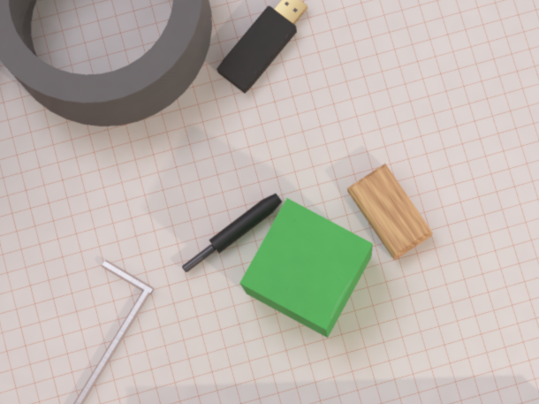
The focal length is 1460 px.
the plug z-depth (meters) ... 0.693
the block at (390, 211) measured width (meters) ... 0.022
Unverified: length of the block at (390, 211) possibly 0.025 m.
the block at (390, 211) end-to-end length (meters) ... 0.041
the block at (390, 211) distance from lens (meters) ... 0.69
